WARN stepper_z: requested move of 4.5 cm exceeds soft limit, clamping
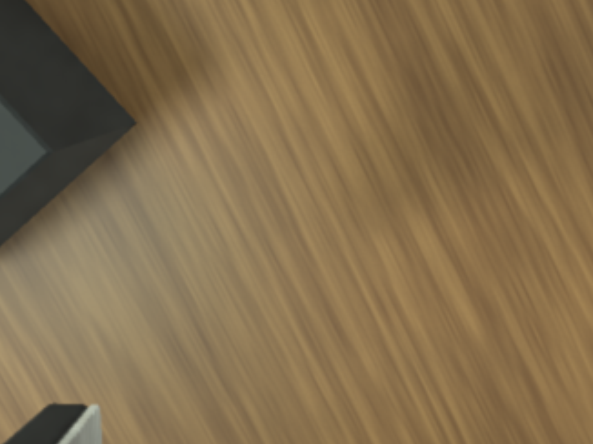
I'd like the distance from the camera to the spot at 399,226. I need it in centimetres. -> 21.9 cm
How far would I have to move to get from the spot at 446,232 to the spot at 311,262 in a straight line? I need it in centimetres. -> 3.9 cm
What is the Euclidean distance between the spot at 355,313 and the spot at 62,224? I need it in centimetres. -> 8.7 cm
